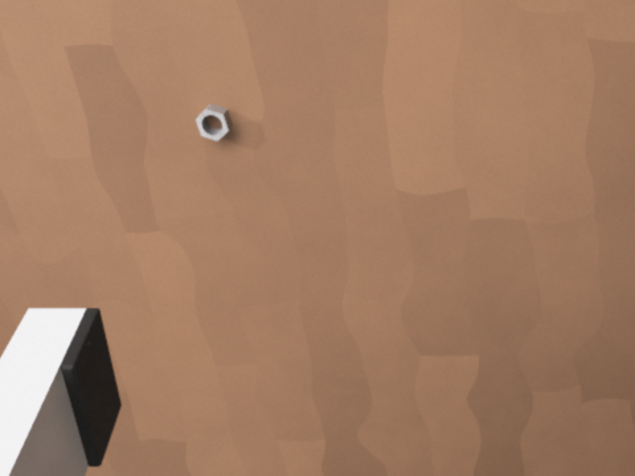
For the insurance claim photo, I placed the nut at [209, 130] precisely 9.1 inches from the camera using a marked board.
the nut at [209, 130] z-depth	9.1 inches.
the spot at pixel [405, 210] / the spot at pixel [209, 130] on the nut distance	2.6 inches.
